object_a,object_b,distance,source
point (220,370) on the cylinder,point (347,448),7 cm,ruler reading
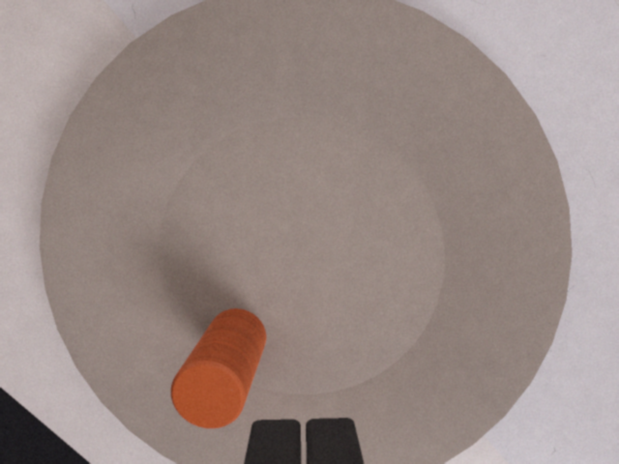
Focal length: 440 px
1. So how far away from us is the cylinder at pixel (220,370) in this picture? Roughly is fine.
The camera is 12 cm from the cylinder at pixel (220,370).
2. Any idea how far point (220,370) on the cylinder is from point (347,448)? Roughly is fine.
I get 7 cm.
